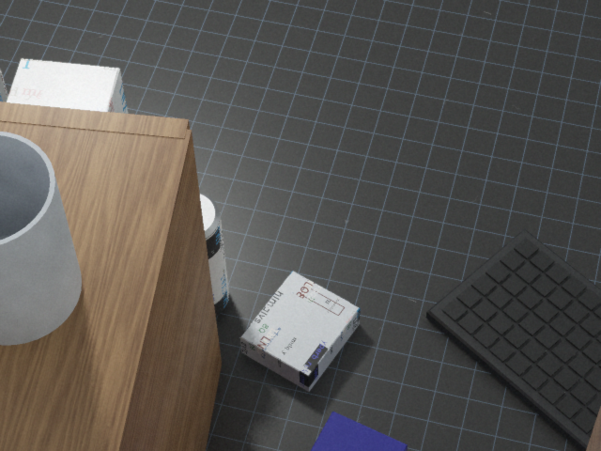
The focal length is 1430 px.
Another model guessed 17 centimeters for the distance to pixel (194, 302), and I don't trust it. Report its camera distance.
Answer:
108.4 centimeters from the camera.
